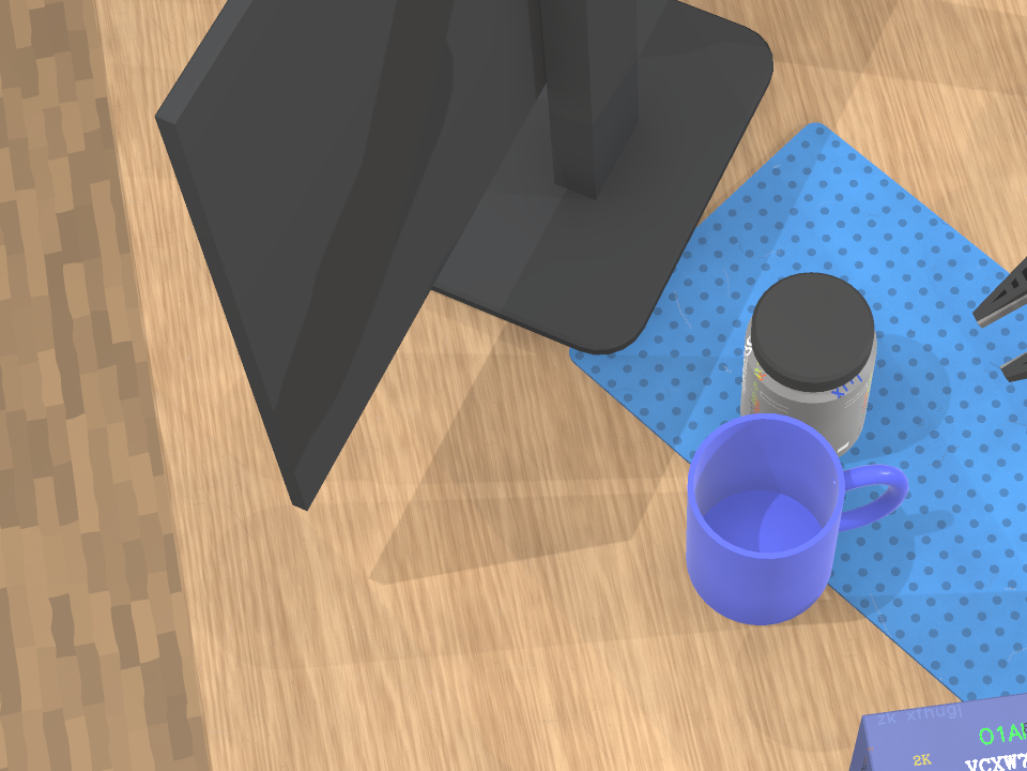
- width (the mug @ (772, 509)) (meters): 0.09
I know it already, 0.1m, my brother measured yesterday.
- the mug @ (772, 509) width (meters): 0.1
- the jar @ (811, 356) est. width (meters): 0.07
